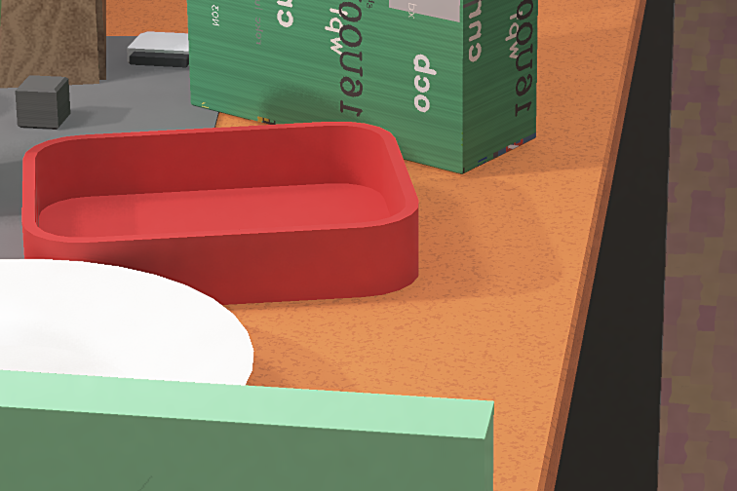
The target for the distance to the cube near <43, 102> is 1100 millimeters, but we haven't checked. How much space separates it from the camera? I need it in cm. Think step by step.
Physical size ≈ 2.7 cm
Opposite edges: (16, 102), (69, 102)
Size in the image = 69 - 16 = 53 px
Focal length ≈ 2560 px
Distance = focal length × physical size / size in the image = 2560 × 2.7 / 53 = 130.4 cm
